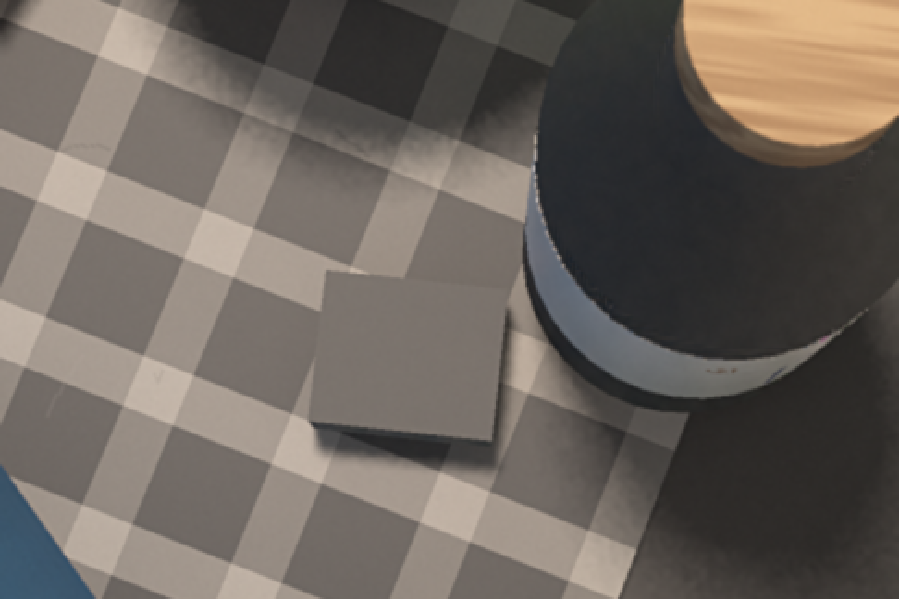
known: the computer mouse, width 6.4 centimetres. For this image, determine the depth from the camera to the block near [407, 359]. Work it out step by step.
Actual span ≈ 3.3 cm
Edge pixels: (317, 348), (497, 368)
Span in the image = √((497 - 317)² + (368 - 348)²) = 181 px
Focal length ≈ 3190 px
Distance = focal length × actual span / span in the image = 3190 × 3.3 / 181 = 58.2 cm
